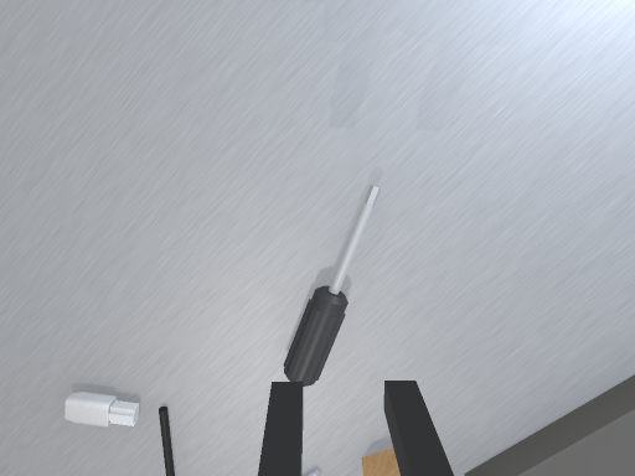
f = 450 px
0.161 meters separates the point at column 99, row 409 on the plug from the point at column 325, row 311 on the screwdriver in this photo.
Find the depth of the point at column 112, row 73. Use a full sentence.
The distance between the lens and the point at column 112, row 73 is 0.25 meters.
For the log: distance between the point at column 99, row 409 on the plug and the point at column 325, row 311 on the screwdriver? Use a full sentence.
A string stretched from the point at column 99, row 409 on the plug to the point at column 325, row 311 on the screwdriver would measure 0.161 meters.
